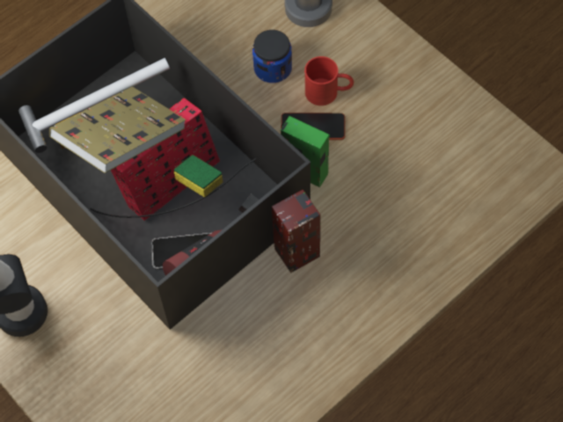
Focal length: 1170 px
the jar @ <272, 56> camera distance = 261 cm
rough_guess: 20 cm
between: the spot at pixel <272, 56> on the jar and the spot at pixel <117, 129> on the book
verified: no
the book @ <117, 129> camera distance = 238 cm
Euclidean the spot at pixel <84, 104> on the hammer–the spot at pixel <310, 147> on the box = 49 cm
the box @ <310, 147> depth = 244 cm
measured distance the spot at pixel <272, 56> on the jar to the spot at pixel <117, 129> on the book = 43 cm
